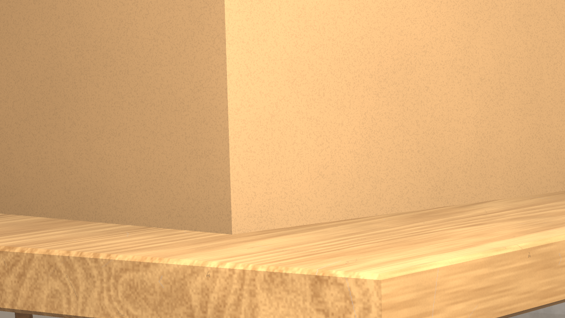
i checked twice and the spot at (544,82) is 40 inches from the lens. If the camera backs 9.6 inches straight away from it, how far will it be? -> 49.6 inches
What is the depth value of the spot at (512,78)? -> 39.2 inches
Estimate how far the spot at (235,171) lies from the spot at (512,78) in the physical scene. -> 8.8 inches
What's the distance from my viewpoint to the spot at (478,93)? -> 38.4 inches
